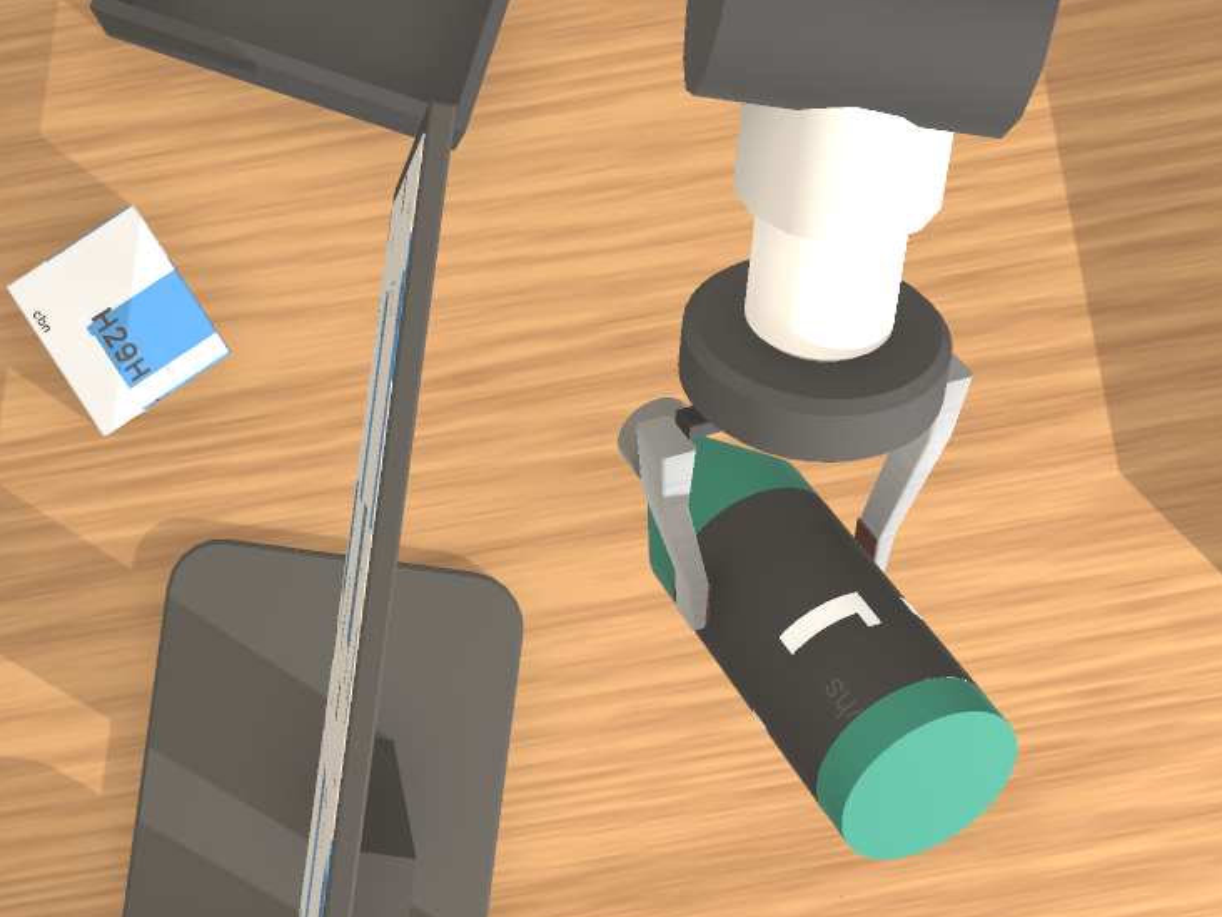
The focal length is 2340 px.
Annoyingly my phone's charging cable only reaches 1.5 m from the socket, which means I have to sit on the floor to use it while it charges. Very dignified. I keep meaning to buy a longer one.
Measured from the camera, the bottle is 0.725 m away.
